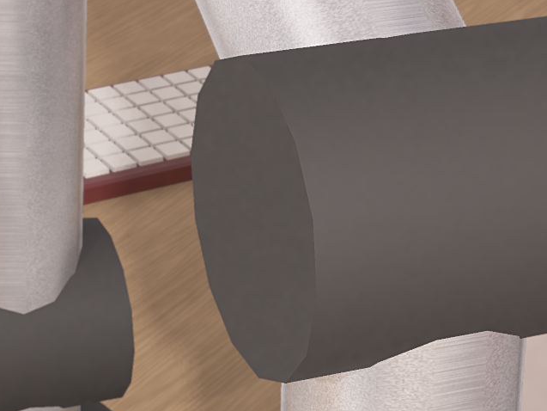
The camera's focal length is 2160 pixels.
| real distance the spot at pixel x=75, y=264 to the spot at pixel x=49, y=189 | 2 in |
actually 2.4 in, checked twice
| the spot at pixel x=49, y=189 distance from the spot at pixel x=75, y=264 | 2.4 in |
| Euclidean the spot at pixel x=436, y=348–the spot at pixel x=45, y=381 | 20.6 in |
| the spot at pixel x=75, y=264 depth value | 45.7 in |
